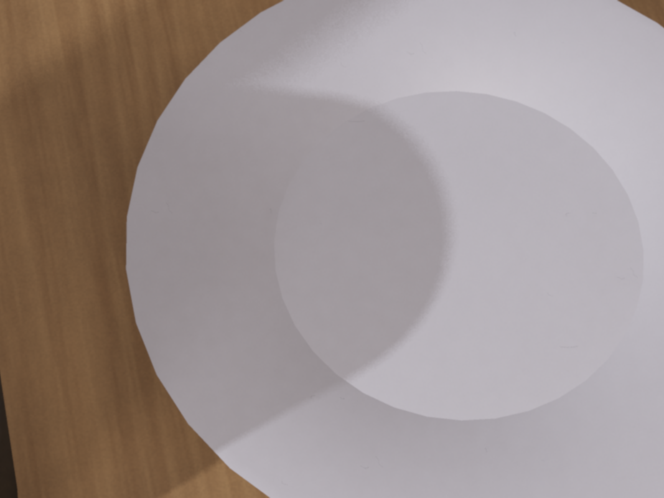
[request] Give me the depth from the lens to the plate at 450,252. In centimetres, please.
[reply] About 35.7 cm.
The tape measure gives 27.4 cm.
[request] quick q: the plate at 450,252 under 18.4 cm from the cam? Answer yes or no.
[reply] No.
